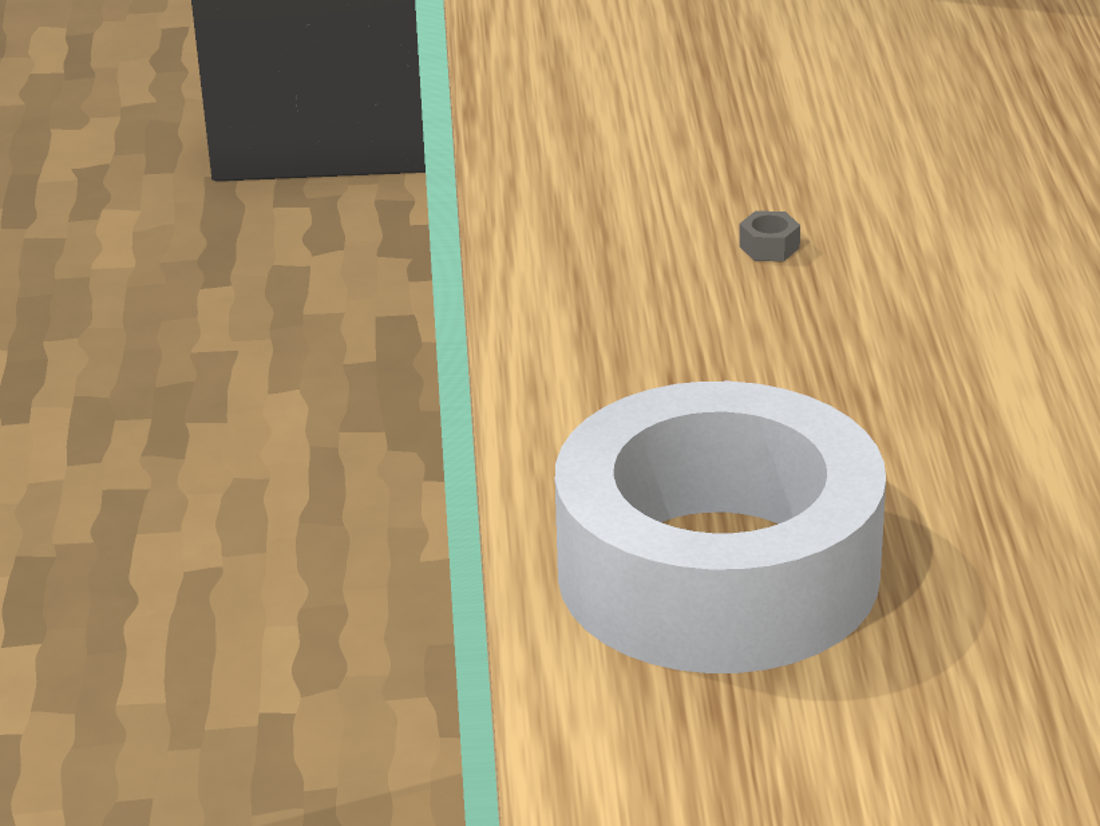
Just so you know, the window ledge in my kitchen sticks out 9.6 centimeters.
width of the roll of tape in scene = 4.8 centimeters.
